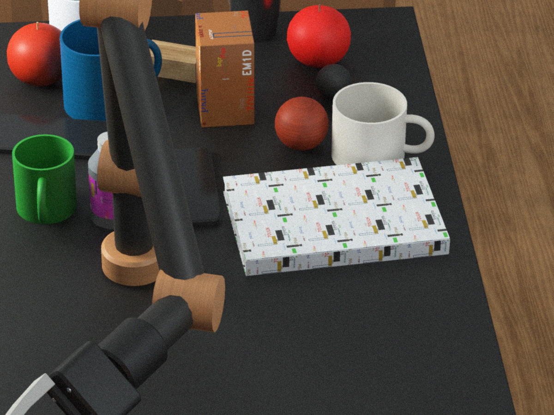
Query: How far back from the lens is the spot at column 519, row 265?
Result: approximately 358 cm
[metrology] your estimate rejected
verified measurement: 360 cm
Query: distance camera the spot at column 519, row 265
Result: 360 cm
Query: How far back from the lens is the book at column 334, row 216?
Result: approximately 264 cm
